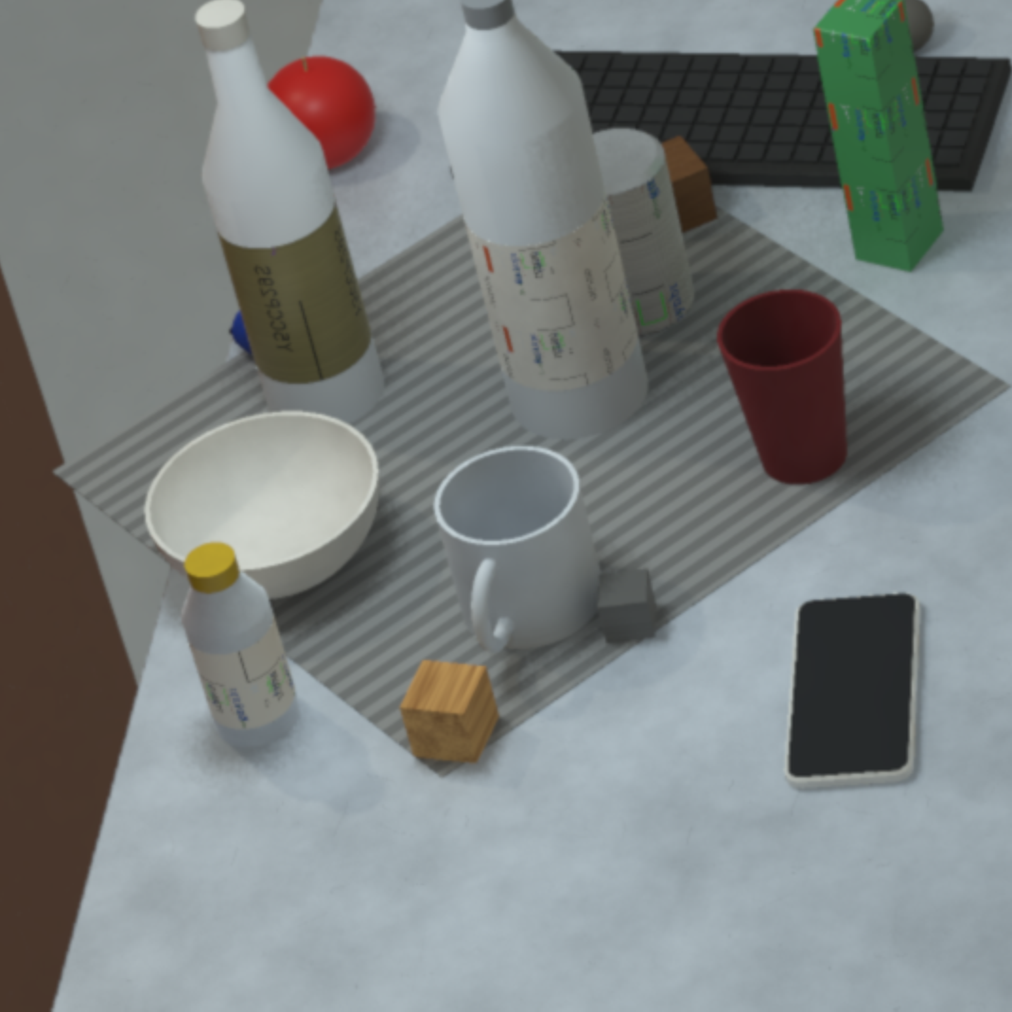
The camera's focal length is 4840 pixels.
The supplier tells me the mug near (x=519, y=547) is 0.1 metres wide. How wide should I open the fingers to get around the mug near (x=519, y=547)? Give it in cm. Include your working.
Actual size = 10.0 cm (as stated)
So the width is 10.0 cm.
